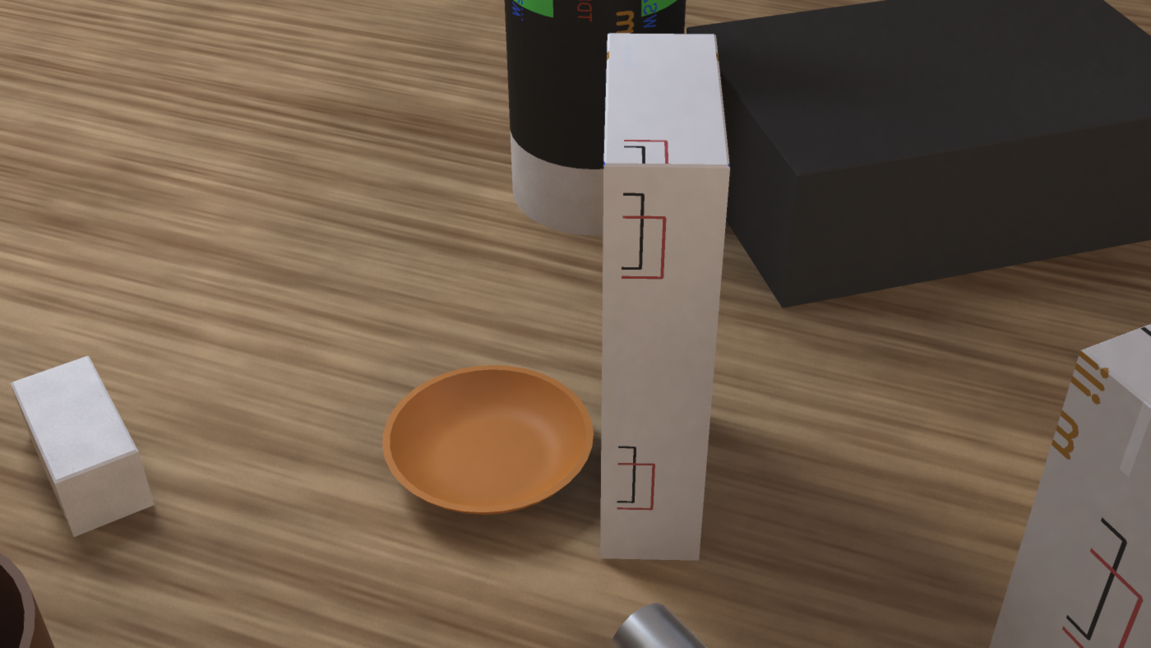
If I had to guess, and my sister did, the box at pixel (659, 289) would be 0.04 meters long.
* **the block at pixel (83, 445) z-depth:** 0.522 meters
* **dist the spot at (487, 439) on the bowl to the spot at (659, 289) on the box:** 0.158 meters
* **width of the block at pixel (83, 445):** 0.033 meters
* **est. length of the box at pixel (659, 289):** 0.197 meters
